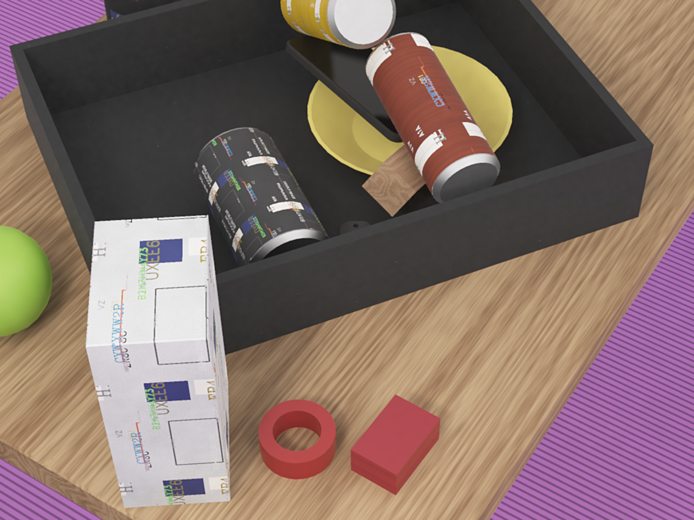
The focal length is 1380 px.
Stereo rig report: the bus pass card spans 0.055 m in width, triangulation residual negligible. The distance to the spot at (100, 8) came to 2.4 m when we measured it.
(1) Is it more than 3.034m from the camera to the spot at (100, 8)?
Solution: no
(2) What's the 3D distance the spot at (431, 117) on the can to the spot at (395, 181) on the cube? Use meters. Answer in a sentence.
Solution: It comes to 0.048m.
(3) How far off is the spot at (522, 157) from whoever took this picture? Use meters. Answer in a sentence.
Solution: The depth is 0.96m.
